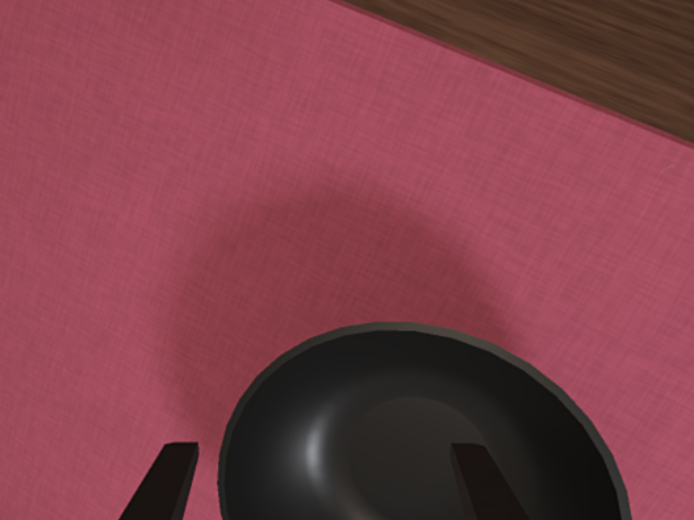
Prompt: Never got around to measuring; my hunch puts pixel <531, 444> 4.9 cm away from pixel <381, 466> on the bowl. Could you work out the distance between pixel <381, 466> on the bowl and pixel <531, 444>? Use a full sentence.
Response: The distance from pixel <381, 466> on the bowl to pixel <531, 444> is 6.2 cm.

